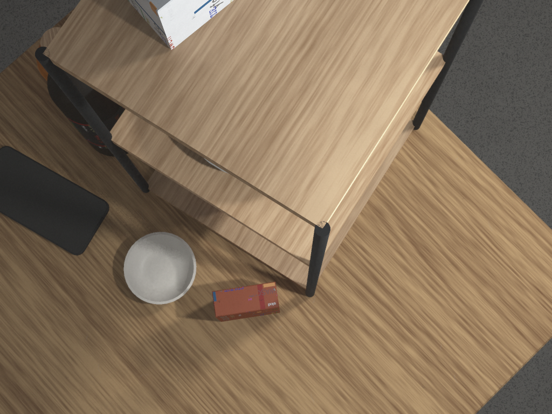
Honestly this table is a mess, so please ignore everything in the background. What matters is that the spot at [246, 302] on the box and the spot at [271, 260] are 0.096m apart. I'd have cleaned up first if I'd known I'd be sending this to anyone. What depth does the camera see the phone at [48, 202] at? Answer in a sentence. The depth of the phone at [48, 202] is 1.16m.
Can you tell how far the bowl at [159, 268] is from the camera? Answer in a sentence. The bowl at [159, 268] sits 1.147m from the camera.
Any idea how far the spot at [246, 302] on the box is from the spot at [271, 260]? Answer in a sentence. The spot at [246, 302] on the box and the spot at [271, 260] are 0.096m apart.
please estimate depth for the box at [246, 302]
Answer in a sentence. Relative to the camera, the box at [246, 302] sits at a depth of 1.055m.
